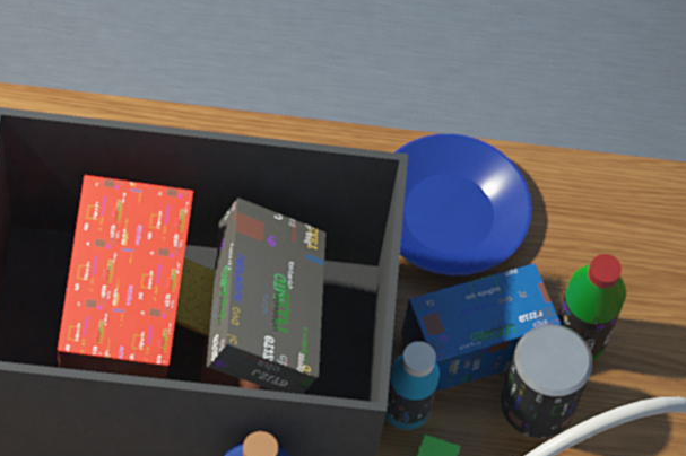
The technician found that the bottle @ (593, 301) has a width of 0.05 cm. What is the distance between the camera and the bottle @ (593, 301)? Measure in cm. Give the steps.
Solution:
0.05 cm can't be right, so I'll go by the picture.
Actual span: about 5.5 cm
Edge pixels: (565, 293), (619, 314)
Apparent span = sqrt((619 - 565)^2 + (314 - 293)^2) = 58 px
Focal length: about 2410 px
Depth = focal length * actual span / apparent span = 2410 * 5.5 / 58 = 228.5 cm
